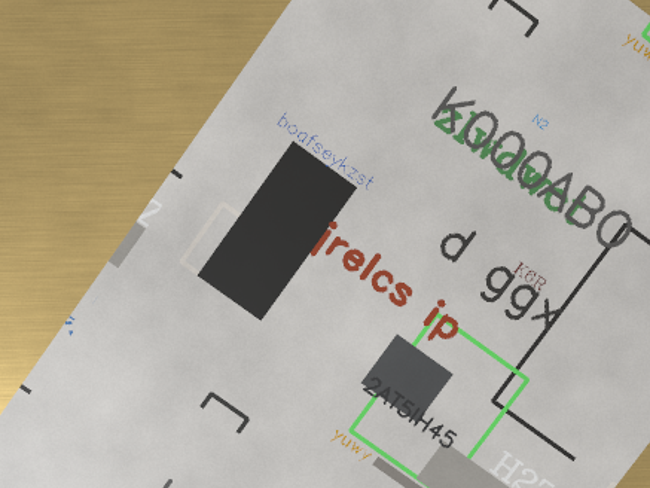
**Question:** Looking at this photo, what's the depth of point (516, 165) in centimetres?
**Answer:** Around 26.1 centimeters.

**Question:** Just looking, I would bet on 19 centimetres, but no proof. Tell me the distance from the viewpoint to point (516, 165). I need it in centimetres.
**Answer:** About 26.1 centimeters.

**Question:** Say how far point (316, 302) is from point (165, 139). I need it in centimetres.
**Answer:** I get 8.3 centimeters.

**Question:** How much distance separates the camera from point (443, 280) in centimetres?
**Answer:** Somewhere near 26.5 centimeters.

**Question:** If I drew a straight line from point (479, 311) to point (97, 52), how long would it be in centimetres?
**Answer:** They're about 17.3 centimeters apart.

